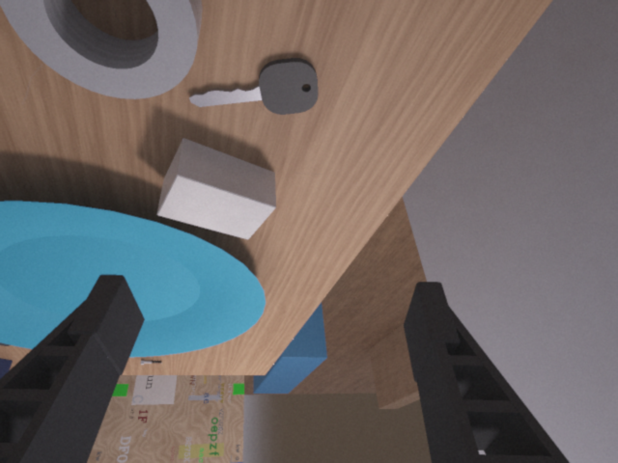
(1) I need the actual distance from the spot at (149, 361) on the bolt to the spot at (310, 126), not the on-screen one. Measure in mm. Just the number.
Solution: 375
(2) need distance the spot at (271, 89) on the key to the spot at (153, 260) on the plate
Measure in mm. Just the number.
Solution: 158
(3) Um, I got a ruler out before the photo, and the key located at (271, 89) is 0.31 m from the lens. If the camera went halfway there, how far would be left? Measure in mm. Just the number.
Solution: 155
